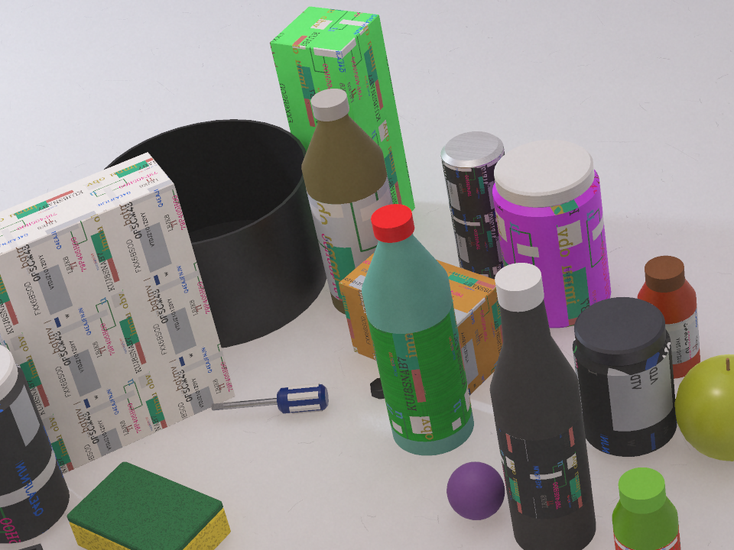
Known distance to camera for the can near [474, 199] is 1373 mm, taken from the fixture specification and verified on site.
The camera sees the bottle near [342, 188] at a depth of 1349 mm.
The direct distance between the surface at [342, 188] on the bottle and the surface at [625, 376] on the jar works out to 302 mm.
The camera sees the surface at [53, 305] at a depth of 1248 mm.
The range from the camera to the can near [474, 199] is 1373 mm.
